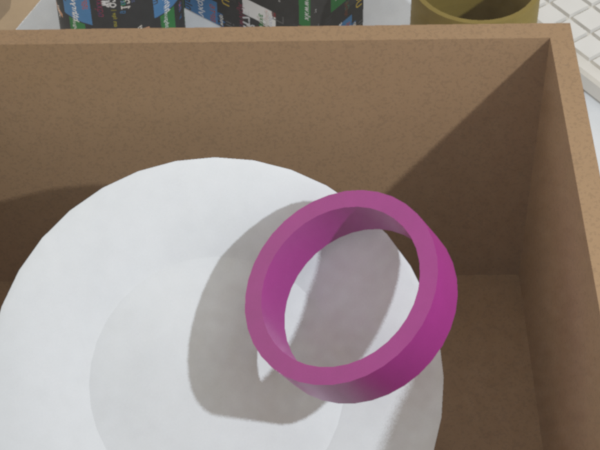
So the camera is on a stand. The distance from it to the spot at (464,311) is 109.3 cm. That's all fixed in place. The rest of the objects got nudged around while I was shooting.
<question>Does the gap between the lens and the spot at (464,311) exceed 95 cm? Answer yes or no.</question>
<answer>Yes</answer>
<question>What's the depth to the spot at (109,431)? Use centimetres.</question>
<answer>93.9</answer>
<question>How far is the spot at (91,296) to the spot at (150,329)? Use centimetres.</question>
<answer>3.9</answer>
